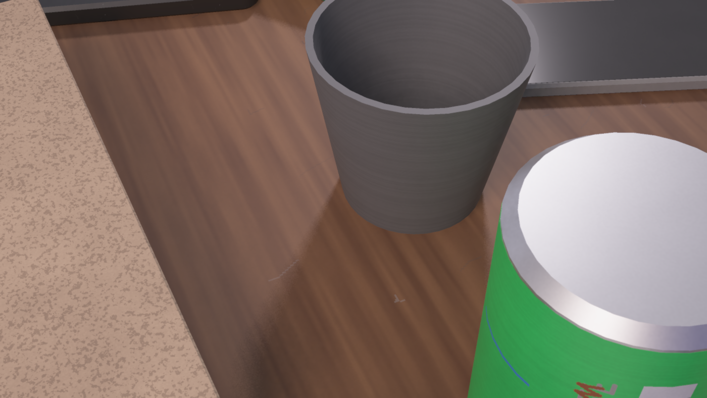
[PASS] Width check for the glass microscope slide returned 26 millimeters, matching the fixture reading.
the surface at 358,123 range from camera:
321 millimeters
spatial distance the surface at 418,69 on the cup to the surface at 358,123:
78 millimeters
